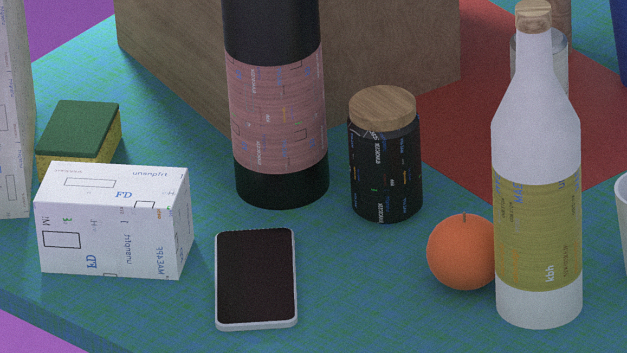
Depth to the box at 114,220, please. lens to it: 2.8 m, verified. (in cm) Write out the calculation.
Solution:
Depth ≈ 280.0 cm (as stated)
So the depth is 280.0 cm.
